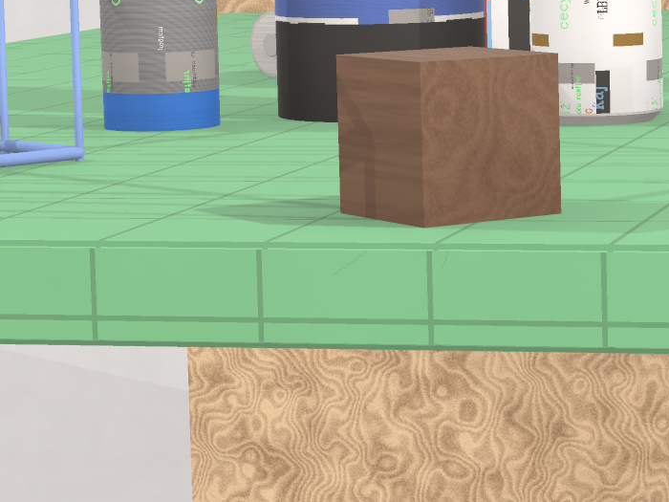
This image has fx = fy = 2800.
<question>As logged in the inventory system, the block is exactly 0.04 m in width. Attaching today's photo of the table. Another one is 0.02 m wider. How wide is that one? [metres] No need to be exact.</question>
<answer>0.06</answer>
